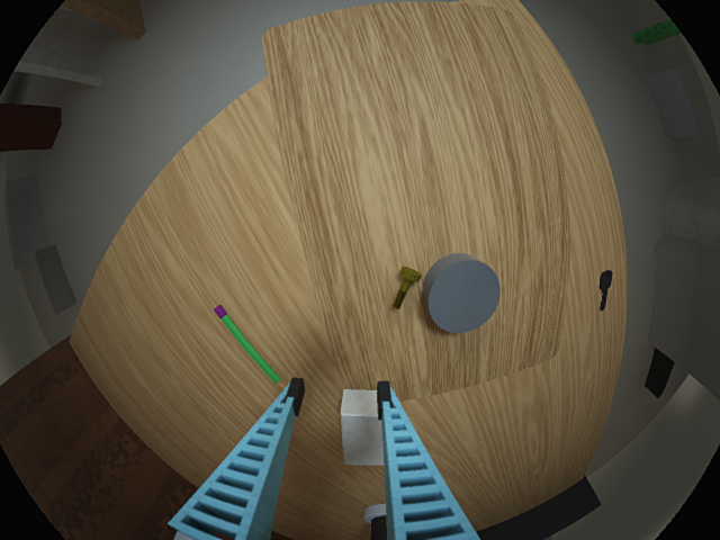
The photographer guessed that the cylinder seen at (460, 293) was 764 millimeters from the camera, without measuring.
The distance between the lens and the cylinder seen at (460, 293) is 151 millimeters.
